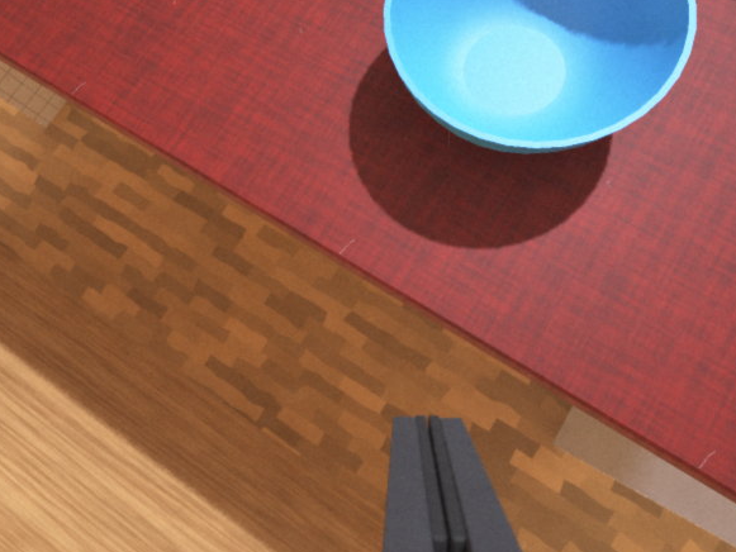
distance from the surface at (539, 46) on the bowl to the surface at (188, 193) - 111.7 cm
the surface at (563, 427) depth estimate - 102.1 cm
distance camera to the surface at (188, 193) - 122.2 cm
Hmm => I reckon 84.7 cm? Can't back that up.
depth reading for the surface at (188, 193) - 122.2 cm
